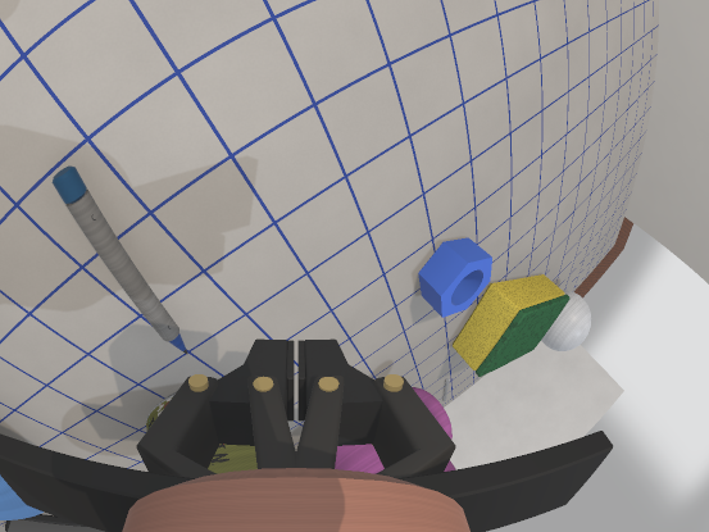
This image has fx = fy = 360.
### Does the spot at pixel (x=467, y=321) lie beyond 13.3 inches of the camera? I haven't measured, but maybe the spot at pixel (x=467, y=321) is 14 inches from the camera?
nope

